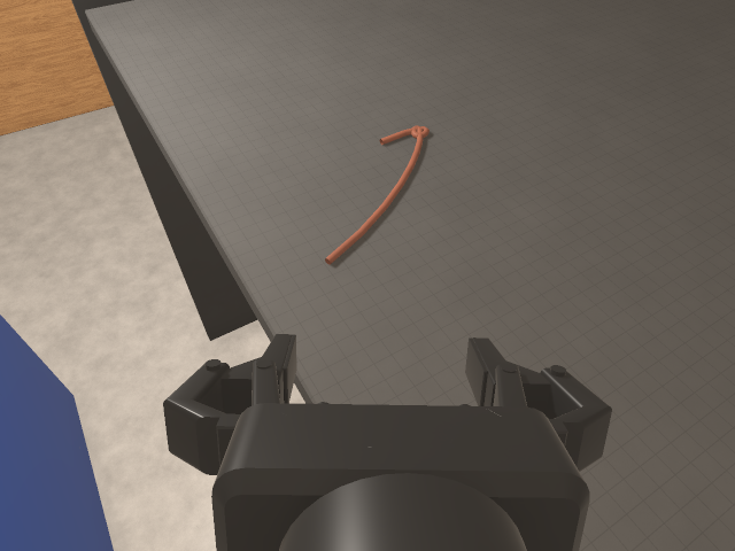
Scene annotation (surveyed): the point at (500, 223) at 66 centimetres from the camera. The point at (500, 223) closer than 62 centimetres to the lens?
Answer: No.
